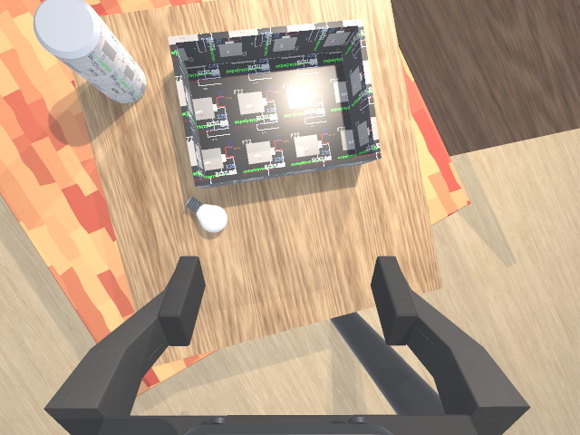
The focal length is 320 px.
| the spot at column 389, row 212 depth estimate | 0.45 m |
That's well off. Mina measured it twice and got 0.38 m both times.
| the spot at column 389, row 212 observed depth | 0.38 m |
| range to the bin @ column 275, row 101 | 0.35 m |
